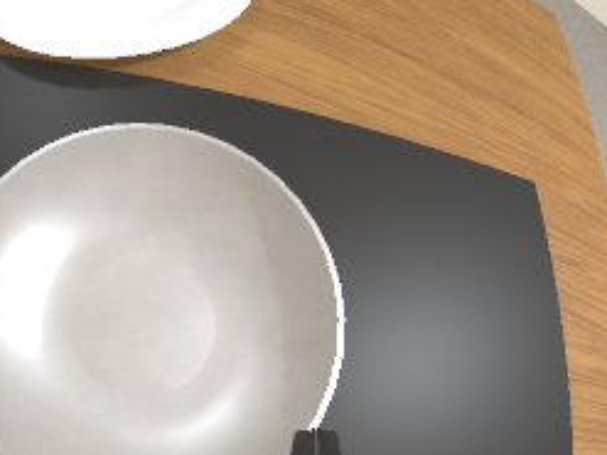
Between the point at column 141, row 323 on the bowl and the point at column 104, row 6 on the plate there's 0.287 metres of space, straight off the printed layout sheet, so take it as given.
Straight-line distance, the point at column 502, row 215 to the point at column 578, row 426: 0.204 metres.
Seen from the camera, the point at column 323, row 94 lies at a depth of 0.364 metres.
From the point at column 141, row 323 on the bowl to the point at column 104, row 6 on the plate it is 0.287 metres.
